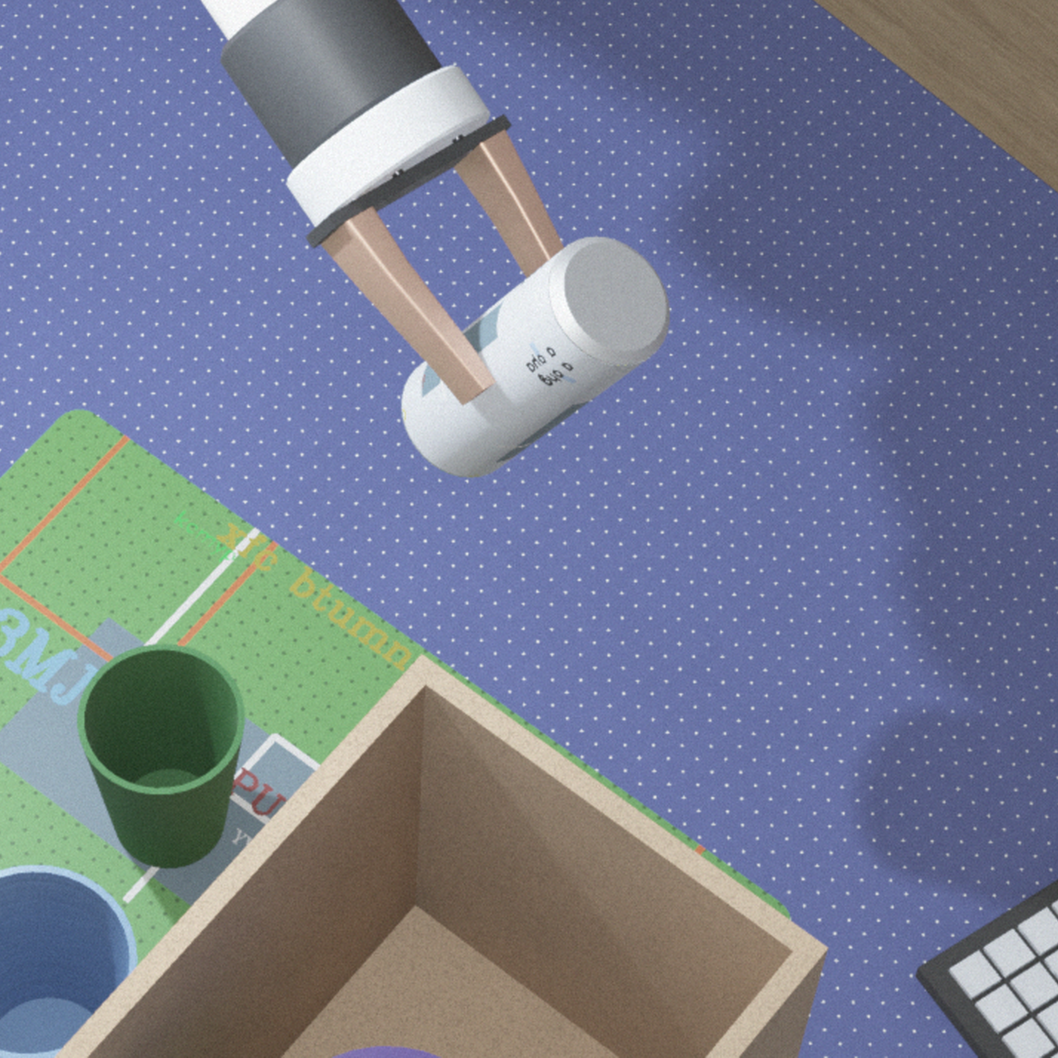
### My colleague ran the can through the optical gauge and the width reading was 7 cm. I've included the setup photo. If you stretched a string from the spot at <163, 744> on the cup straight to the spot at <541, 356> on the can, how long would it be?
47 cm

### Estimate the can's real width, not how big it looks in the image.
7 cm

